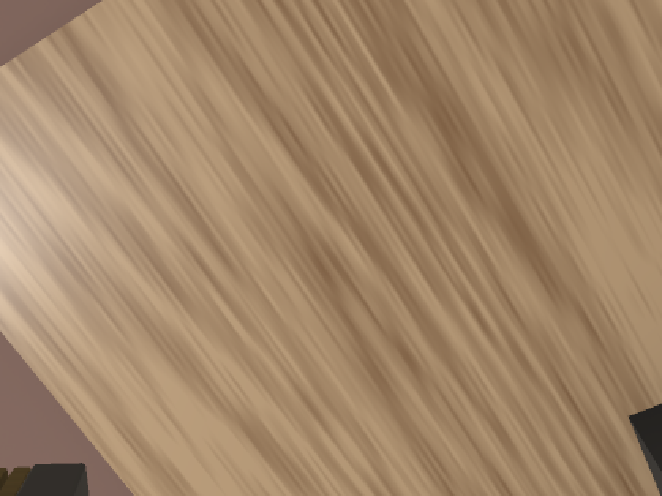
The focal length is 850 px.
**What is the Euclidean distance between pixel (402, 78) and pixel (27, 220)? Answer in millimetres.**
94

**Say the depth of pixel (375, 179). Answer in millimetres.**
197

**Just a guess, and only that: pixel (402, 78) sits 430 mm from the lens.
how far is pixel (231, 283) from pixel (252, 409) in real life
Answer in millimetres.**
35

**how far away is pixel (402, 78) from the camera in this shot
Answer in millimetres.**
188

